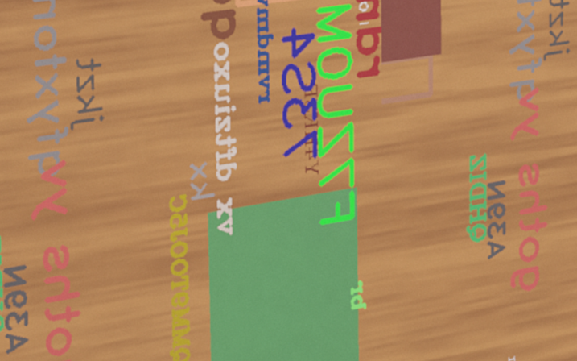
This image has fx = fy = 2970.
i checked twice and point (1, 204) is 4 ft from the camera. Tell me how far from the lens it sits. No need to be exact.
4 ft.
